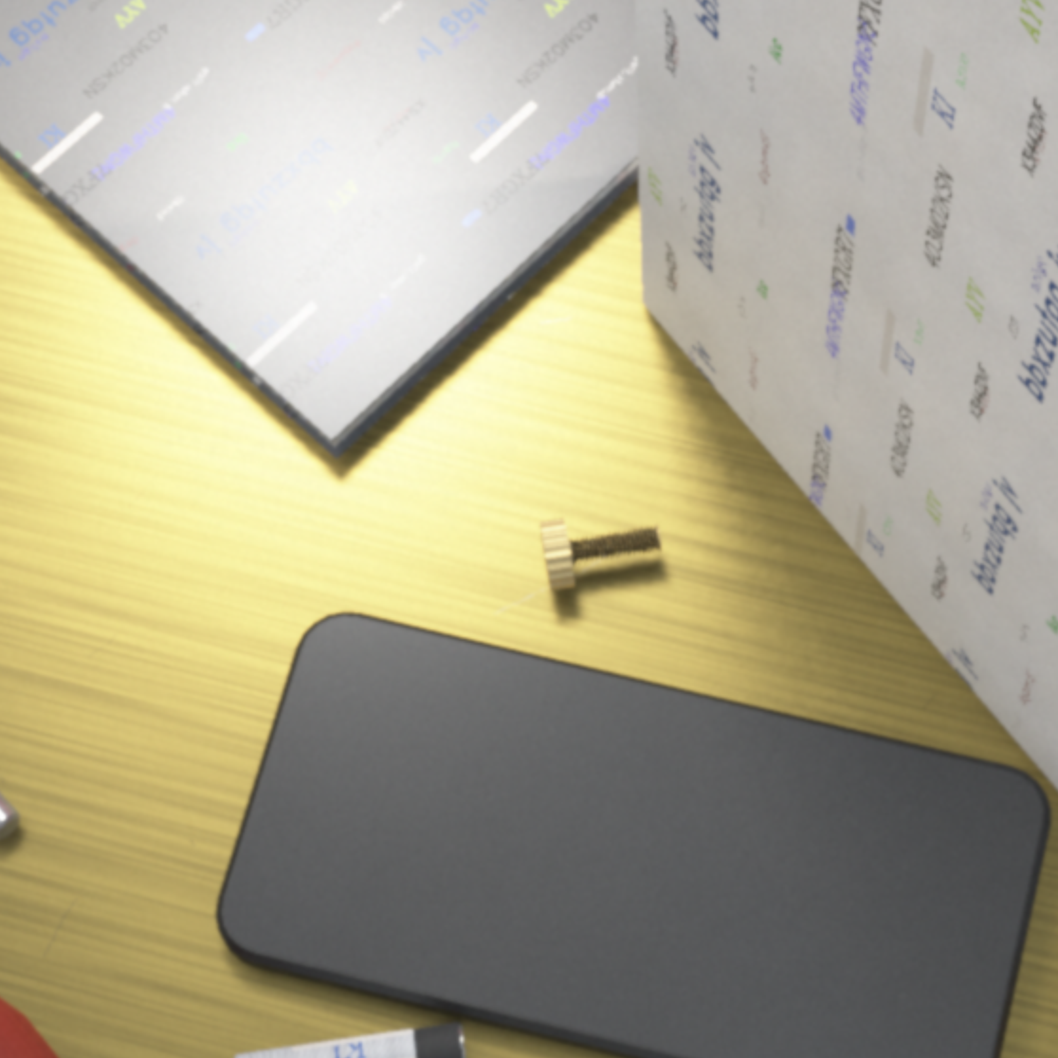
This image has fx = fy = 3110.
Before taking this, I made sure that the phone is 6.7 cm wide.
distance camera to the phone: 54.8 cm
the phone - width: 6.7 cm
